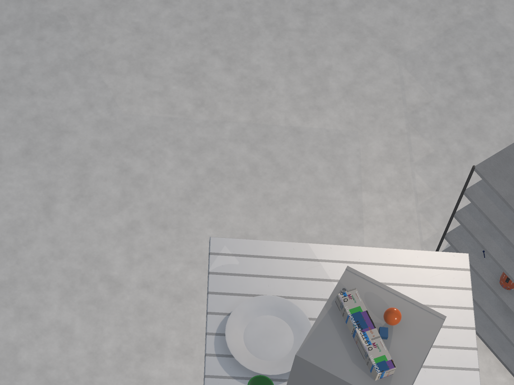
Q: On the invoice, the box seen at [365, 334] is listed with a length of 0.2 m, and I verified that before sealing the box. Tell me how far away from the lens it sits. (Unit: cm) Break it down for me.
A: Physical size ≈ 20.0 cm (as stated)
Endpoints: (344, 291), (386, 376)
Size in pixels = √((386 - 344)² + (376 - 291)²) = 95 px
Focal length ≈ 1260 px
Depth = focal length · physical size / size in pixels = 1260 · 20.0 / 95 = 265.3 cm
